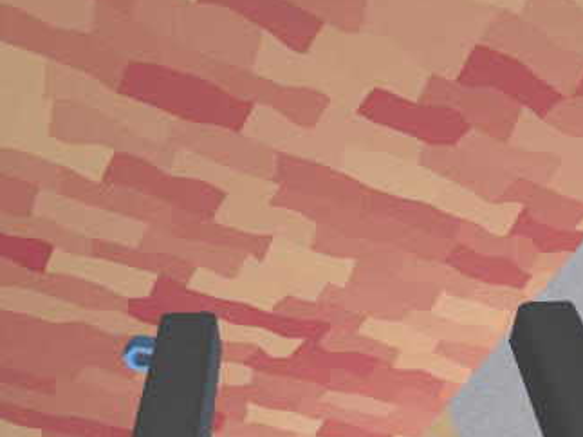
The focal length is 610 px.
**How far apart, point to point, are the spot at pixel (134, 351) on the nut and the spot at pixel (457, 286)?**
approximately 25.9cm

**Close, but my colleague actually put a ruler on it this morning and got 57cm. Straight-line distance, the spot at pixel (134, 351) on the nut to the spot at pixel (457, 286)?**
57cm

